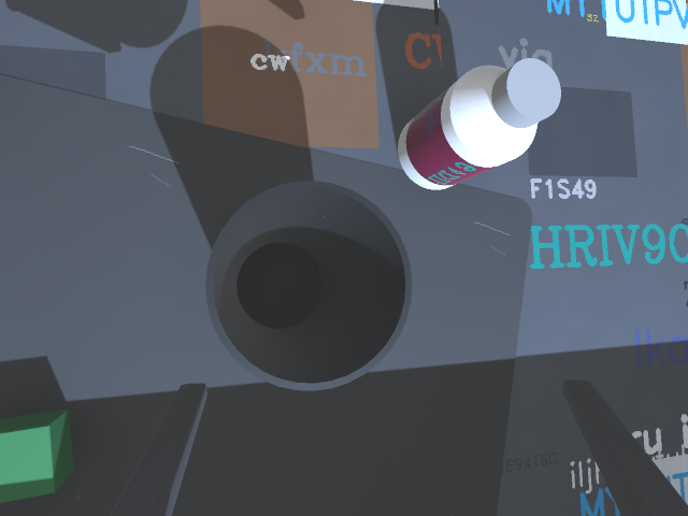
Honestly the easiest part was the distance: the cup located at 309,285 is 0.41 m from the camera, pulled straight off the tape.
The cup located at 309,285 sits 0.41 m from the camera.
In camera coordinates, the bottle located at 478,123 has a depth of 0.333 m.
